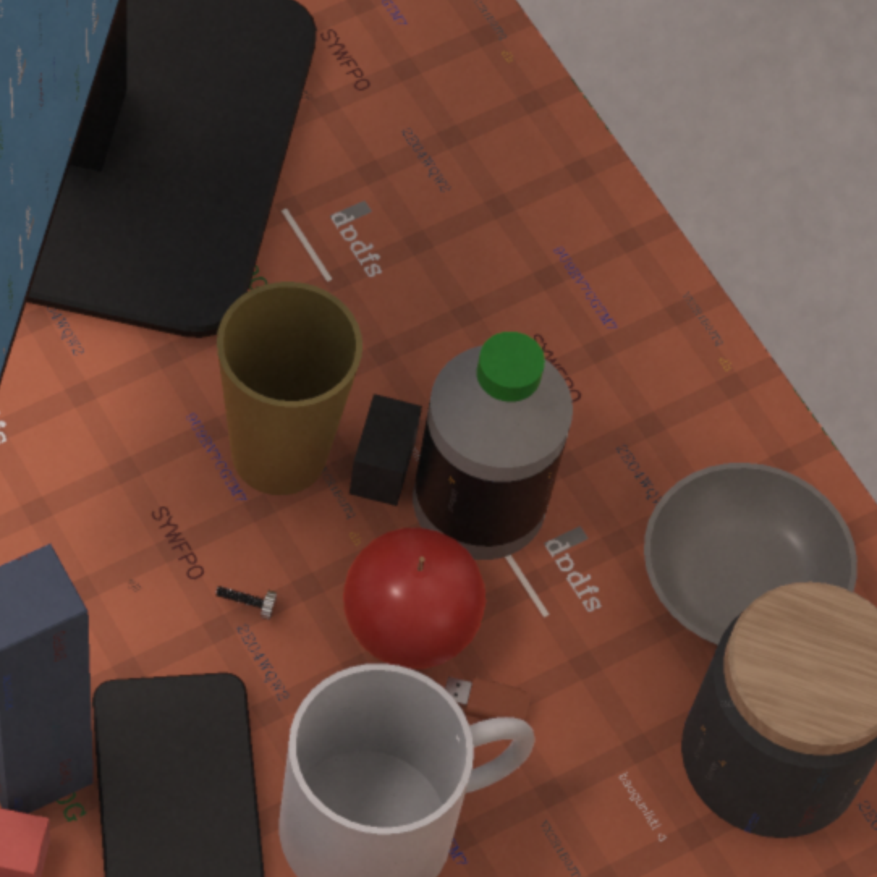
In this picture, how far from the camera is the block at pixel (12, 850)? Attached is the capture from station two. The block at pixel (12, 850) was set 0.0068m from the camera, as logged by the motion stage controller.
It looks closer to 1.33m, so I'd double-check that 0.0068m.

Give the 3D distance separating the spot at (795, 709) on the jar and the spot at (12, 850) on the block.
0.36m

